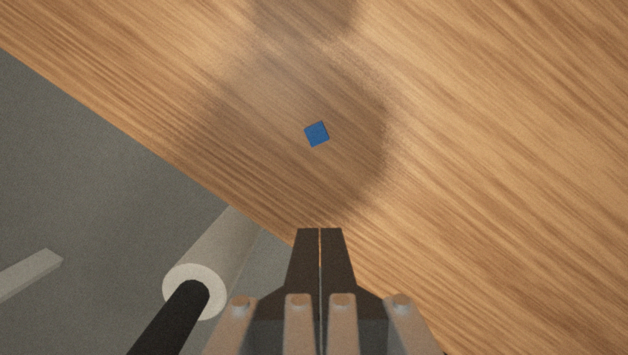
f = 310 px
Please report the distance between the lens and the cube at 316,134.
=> 35.7 centimeters
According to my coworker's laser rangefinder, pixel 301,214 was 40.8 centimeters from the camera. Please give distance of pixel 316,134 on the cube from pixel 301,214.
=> 11.3 centimeters
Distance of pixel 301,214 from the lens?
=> 40.8 centimeters
